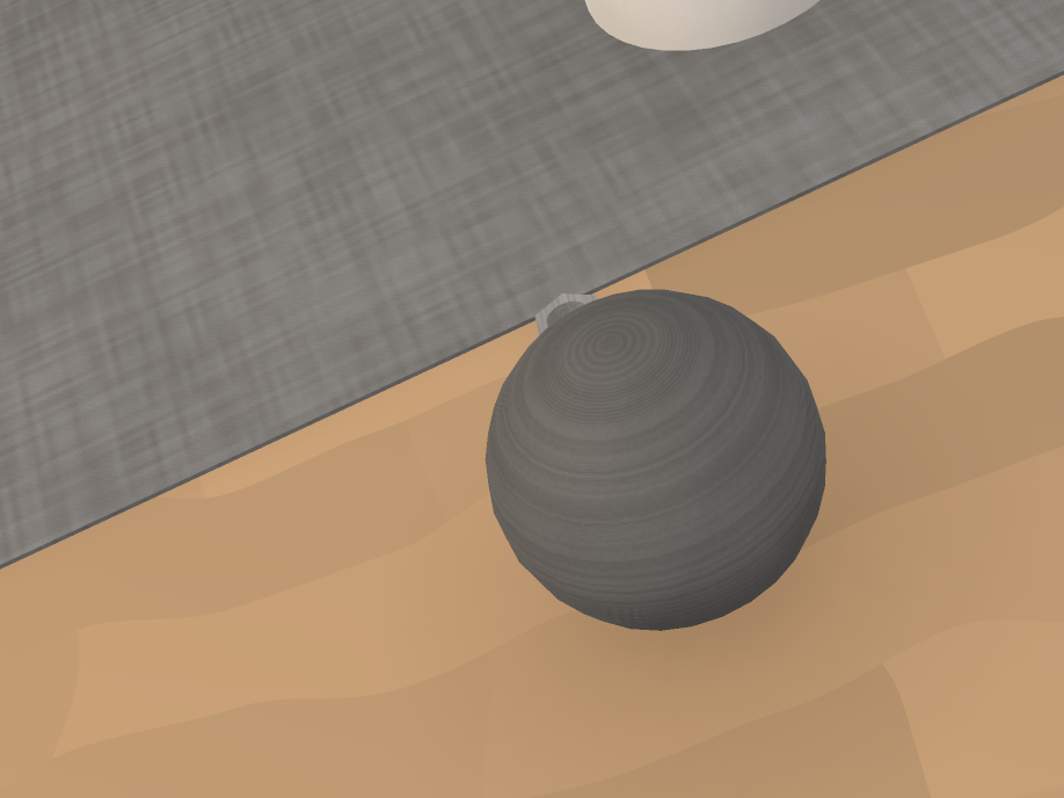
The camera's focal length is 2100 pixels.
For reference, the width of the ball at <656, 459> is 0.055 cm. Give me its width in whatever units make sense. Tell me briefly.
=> That 0.055 cm doesn't fit this picture. I'd estimate 0.055 m.
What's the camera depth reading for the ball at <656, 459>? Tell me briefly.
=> The camera is 0.323 m from the ball at <656, 459>.
